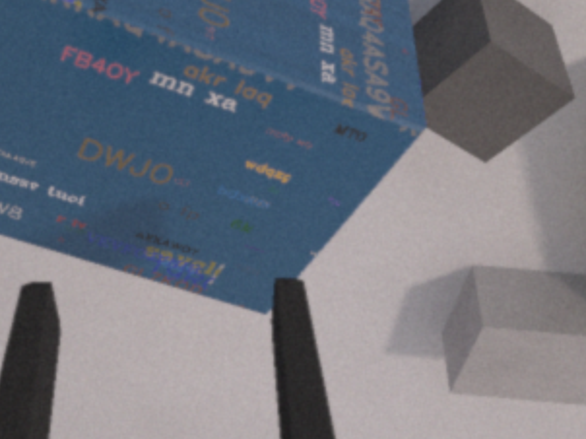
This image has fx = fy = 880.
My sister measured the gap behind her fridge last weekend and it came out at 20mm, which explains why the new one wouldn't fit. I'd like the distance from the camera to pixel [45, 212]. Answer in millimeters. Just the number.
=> 170
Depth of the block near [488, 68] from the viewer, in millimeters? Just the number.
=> 208
